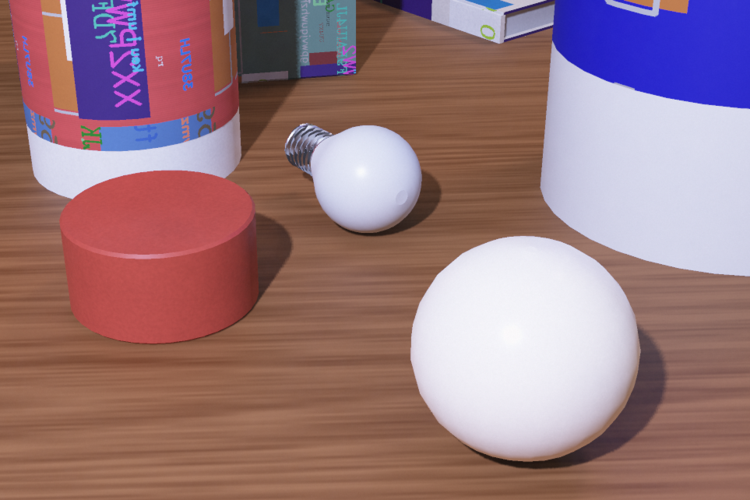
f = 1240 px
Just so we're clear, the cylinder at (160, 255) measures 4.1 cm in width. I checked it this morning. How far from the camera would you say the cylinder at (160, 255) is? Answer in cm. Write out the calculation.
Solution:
Real size: about 4.1 cm (from the question)
Edge pixels: (64, 262), (257, 251)
Size in pixels = sqrt((257 - 64)^2 + (262 - 251)^2) = 193 px
Depth = focal length * real size / size in pixels = 1240 * 4.1 / 193 = 26.3 cm
